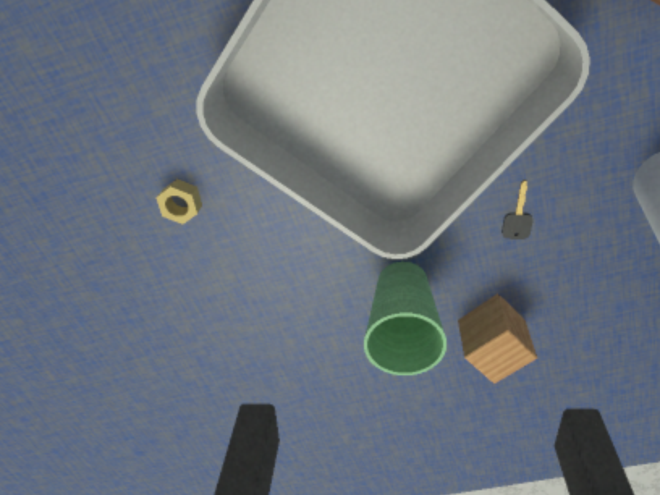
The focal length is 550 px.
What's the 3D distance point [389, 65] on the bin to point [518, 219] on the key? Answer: approx. 7 inches
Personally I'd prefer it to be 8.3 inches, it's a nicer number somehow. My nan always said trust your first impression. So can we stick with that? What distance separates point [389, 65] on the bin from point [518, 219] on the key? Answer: approx. 7 inches
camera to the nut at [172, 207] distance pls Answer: approx. 19.9 inches
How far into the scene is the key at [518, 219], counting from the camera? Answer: approx. 19 inches
